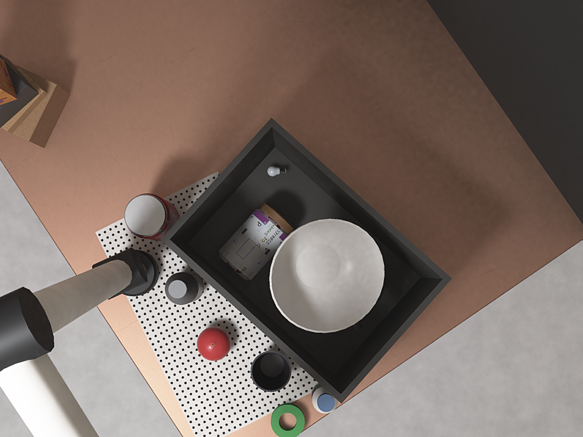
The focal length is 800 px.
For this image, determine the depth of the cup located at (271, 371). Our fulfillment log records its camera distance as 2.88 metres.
2.88 metres
